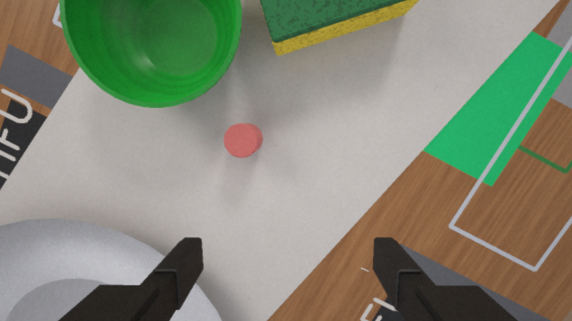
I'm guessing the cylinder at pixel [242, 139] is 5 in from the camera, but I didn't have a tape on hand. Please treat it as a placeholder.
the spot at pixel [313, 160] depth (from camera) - 8 in
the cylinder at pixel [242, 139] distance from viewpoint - 7 in
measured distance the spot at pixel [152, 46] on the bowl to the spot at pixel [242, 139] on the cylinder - 4 in
